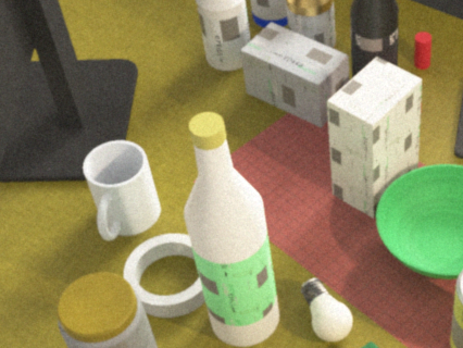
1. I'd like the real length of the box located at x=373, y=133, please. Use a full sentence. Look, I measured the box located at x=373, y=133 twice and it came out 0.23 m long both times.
The span of the box located at x=373, y=133 along its longest direction is 0.23 m.
